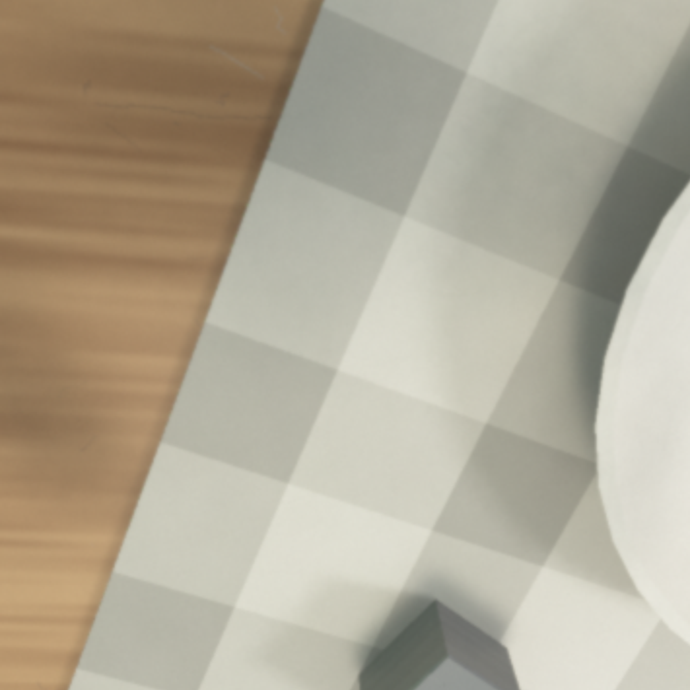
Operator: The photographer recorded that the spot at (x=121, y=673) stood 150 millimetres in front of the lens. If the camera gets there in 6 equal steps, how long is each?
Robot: That would be 25 millimetres.
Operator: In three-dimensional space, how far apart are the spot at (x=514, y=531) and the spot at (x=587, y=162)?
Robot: I get 55 millimetres.
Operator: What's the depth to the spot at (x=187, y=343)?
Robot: The camera is 132 millimetres from the spot at (x=187, y=343).
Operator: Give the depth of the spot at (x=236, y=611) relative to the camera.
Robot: That's 147 millimetres.
